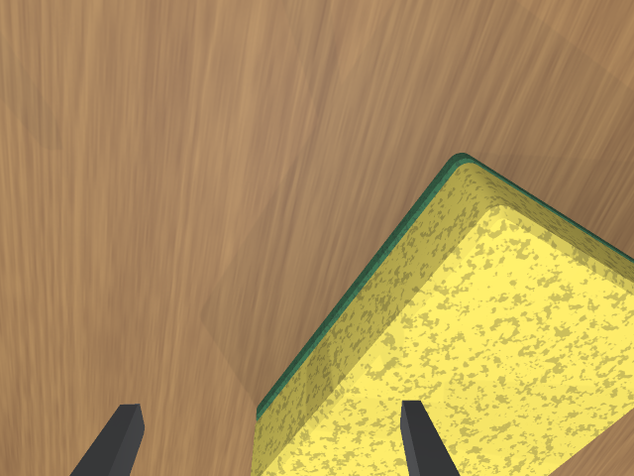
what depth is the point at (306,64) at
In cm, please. Somewhere near 12.2 centimeters.
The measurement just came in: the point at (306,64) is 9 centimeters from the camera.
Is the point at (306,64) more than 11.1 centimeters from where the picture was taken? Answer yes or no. no
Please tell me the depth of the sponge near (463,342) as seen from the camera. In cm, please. The depth is 9 centimeters.
